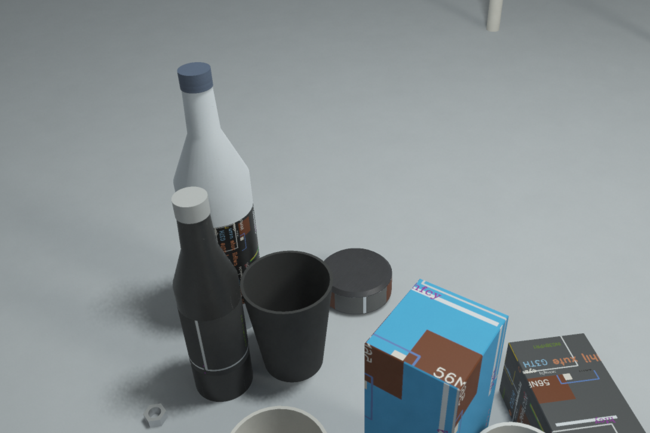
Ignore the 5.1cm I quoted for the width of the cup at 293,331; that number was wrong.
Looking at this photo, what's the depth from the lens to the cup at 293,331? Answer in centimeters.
60.1cm.
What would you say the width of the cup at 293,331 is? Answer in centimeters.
7.8cm.
